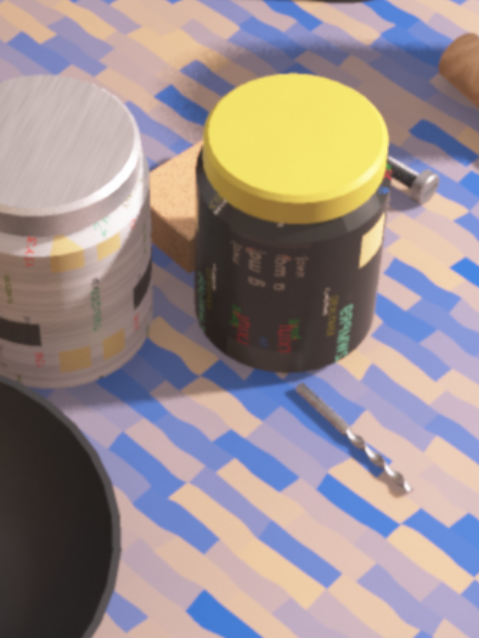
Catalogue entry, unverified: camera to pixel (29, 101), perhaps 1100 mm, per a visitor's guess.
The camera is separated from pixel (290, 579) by 658 mm.
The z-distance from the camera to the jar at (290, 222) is 654 mm.
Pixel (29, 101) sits 674 mm from the camera.
